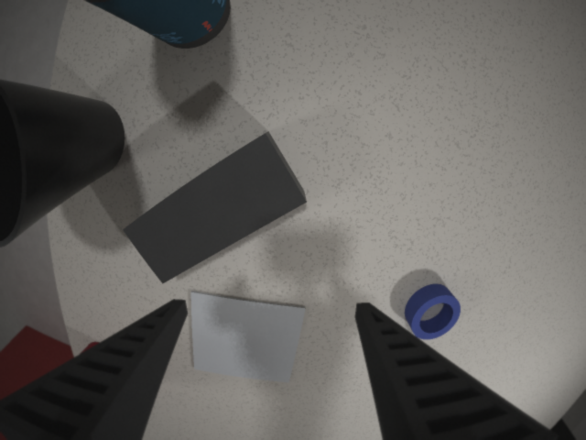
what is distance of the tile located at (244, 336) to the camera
24.8 cm
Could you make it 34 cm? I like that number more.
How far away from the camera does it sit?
24.8 cm
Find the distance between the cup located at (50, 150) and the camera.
10.6 cm
